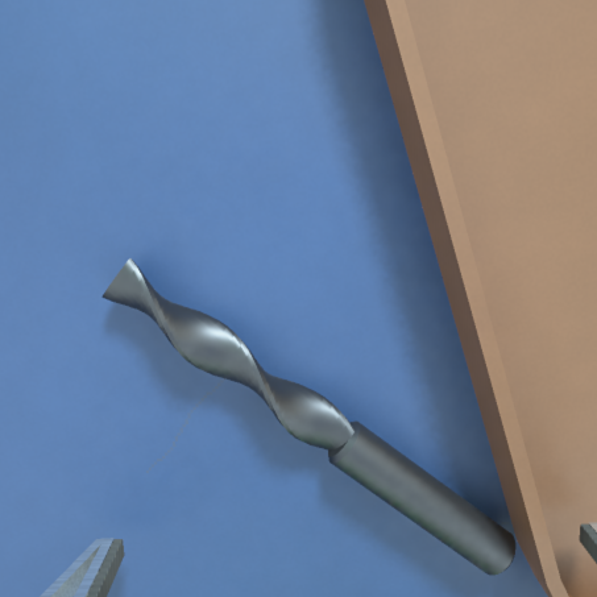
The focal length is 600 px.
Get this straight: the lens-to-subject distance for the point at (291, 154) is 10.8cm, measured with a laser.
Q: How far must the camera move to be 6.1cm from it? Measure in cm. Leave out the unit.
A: 4.7
